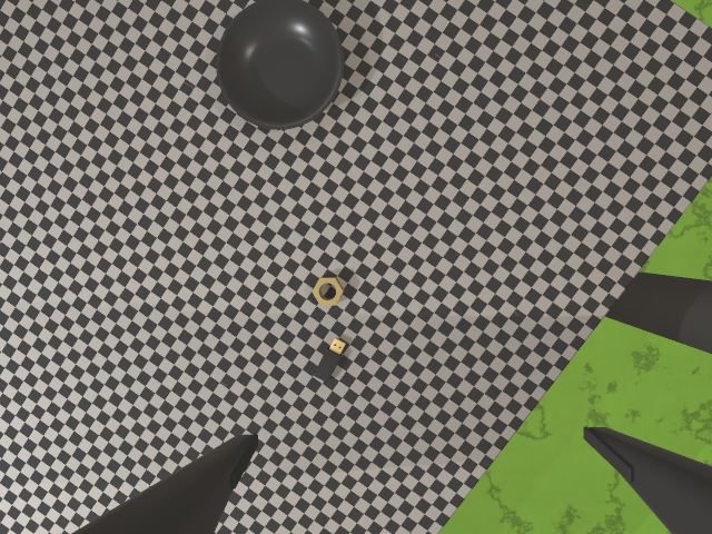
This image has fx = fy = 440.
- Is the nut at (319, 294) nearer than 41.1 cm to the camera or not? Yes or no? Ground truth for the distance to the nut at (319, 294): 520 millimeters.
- No.
